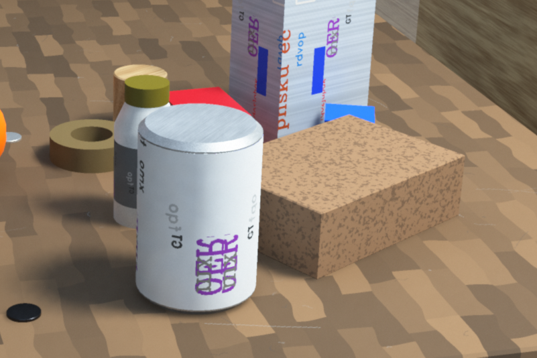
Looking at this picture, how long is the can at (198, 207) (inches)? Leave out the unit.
5
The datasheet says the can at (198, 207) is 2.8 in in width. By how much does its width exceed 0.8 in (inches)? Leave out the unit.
2
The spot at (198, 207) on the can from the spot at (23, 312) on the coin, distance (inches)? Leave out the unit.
4.7
